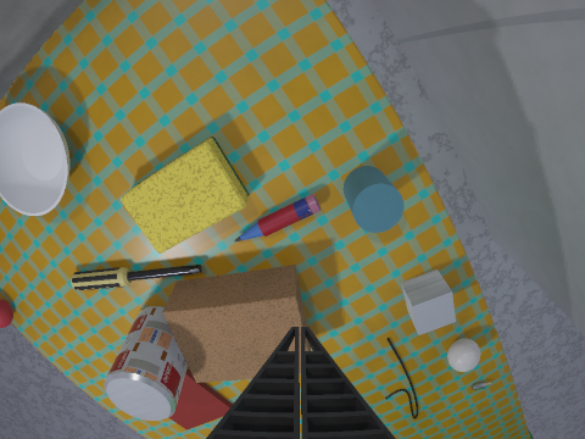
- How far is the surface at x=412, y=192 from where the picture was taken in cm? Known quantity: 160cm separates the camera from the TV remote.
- Depth: 32.7cm.
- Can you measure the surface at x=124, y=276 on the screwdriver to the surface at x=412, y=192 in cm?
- Just about 30cm.
